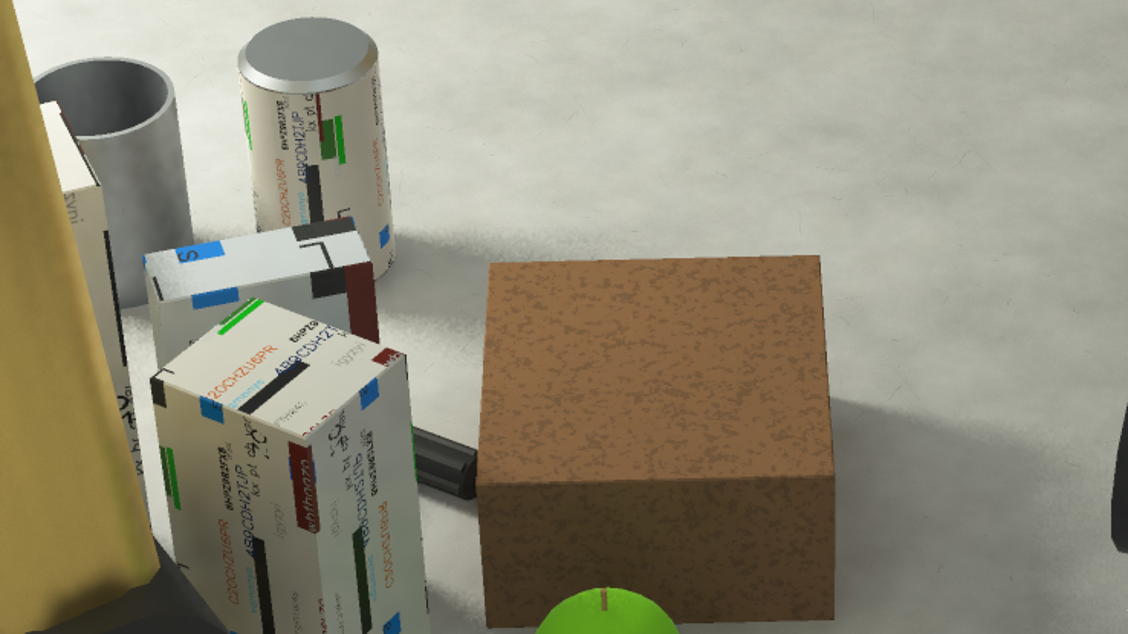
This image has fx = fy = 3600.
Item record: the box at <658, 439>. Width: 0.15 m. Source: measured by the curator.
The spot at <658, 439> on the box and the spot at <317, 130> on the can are 0.27 m apart.
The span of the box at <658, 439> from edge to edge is 0.15 m.
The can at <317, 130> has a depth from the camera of 1.69 m.
